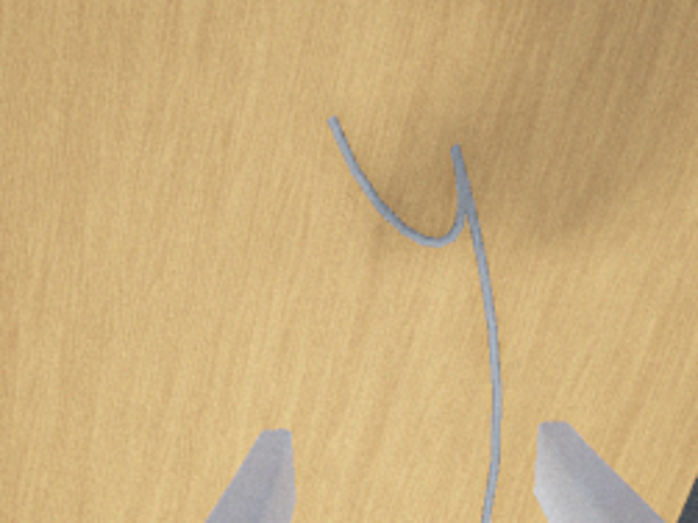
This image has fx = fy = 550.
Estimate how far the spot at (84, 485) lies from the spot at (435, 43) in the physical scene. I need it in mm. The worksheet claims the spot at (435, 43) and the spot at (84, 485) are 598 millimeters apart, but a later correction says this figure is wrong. 361 millimeters.
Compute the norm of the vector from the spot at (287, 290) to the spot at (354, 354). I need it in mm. 58 millimeters.
